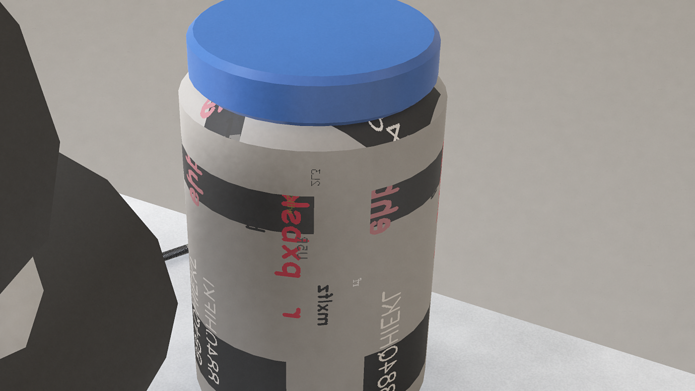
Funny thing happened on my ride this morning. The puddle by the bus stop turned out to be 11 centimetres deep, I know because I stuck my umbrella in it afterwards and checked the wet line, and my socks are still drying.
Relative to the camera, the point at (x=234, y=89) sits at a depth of 28 centimetres.
